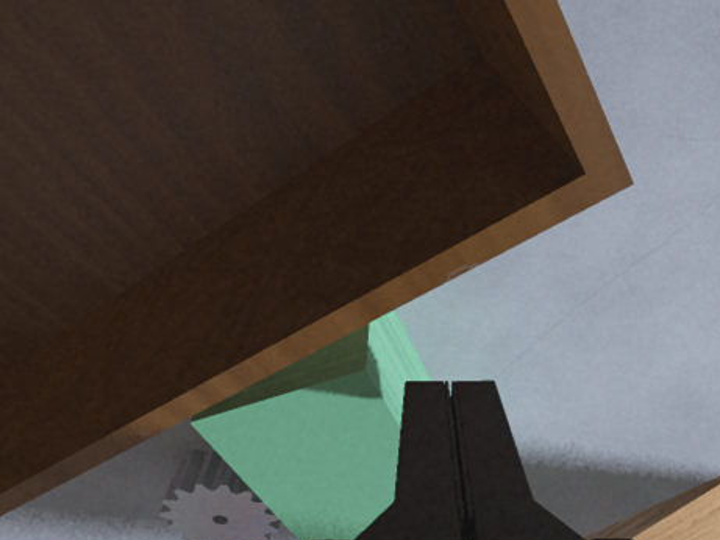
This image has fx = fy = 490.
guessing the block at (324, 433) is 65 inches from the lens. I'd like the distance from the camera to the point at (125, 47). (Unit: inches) It's 4.6 inches away.
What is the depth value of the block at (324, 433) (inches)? That's 4.8 inches.
